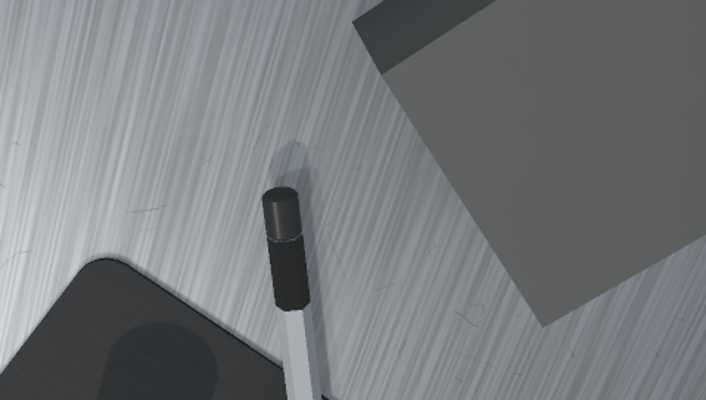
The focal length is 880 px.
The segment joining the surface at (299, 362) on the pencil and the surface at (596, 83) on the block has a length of 118 mm.
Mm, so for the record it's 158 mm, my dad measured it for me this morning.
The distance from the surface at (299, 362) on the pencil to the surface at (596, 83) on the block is 158 mm.
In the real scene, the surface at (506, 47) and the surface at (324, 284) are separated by 141 mm, point to point.
